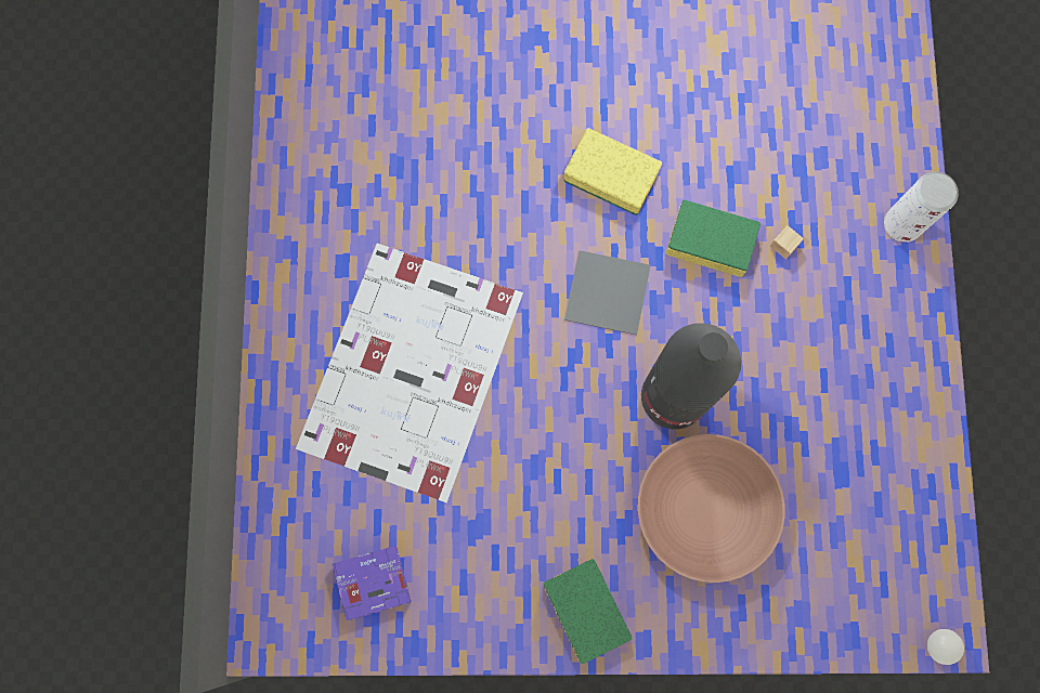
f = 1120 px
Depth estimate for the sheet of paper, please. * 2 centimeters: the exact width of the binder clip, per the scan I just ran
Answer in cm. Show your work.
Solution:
True span ~ 20.9 cm
Opposite edges: (337, 344), (484, 398)
Span in pixels = sqrt((484 - 337)**2 + (398 - 344)**2) = 157 px
Distance from the camera = focal length * true span / span in pixels = 1120 * 20.9 / 157 = 149.1 cm
